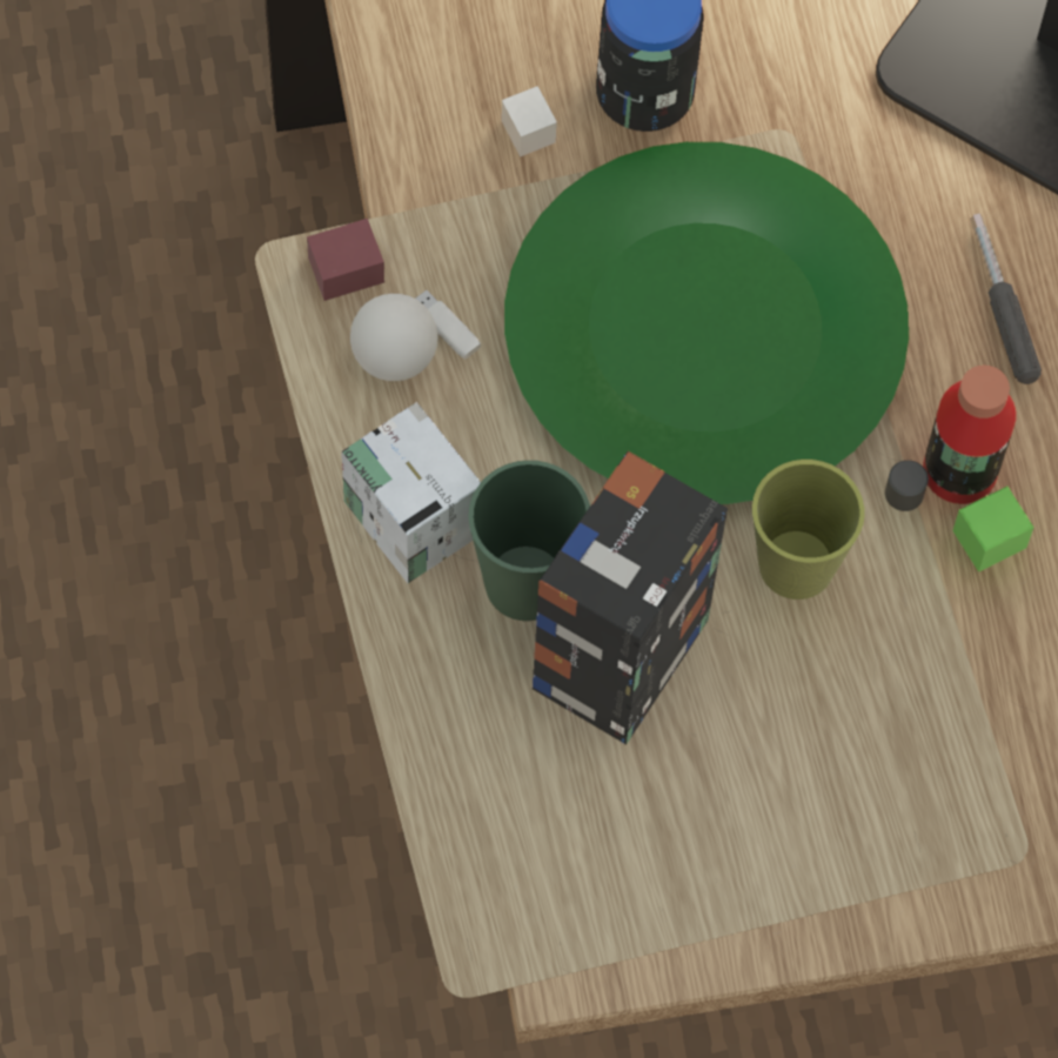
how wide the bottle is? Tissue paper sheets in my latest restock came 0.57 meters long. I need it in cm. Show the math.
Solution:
Depth ≈ 242.7 cm
Opposite edges: (933, 423), (1008, 445)
Span in the image = √((1008 - 933)² + (445 - 423)²) = 78 px
Focal length ≈ 3890 px
Real span = depth × span in the image / focal length = 242.7 × 78 / 3890 = 4.9 cm
